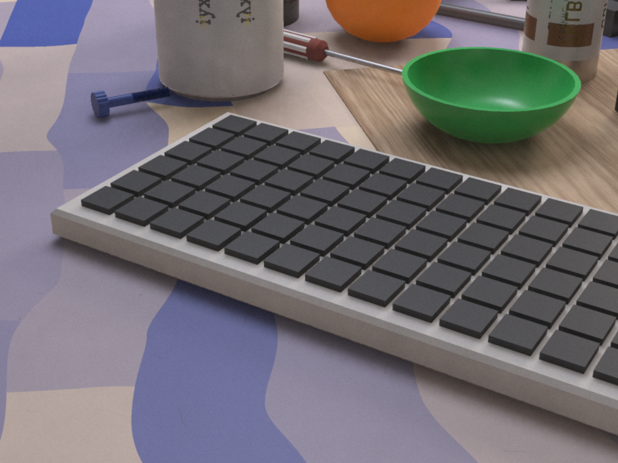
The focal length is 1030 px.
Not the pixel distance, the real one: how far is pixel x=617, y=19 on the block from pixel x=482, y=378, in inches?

16.2in

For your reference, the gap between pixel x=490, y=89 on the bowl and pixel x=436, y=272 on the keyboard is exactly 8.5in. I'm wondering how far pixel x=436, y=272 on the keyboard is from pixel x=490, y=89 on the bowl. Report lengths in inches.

8.5in

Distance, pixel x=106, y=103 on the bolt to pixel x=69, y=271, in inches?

6.2in

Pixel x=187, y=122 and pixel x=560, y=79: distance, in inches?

8.1in

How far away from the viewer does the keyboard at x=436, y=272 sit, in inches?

15.6in

